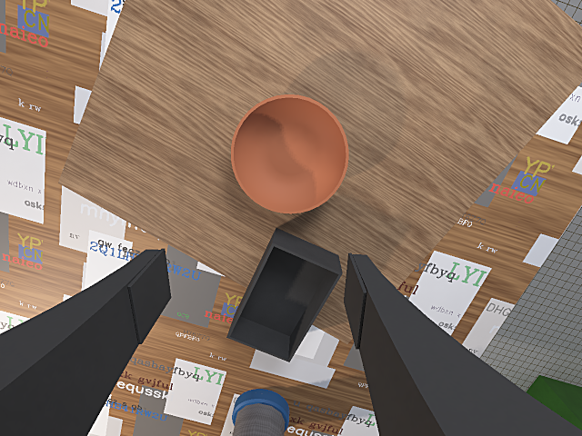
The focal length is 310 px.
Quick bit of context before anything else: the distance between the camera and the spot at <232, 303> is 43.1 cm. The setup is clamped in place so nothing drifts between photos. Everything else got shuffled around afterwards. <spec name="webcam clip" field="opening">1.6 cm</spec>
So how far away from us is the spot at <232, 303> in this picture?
43.1 cm
